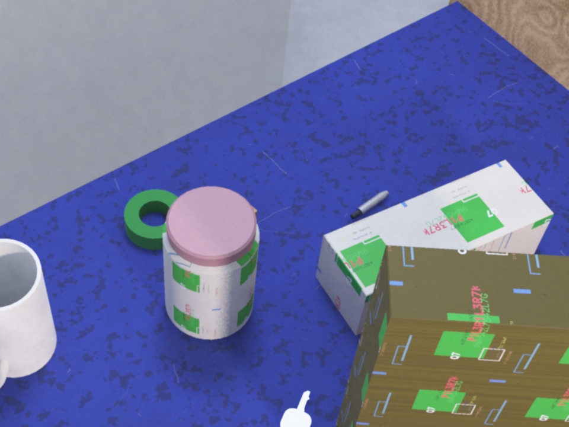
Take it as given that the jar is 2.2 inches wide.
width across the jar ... 2.2 inches
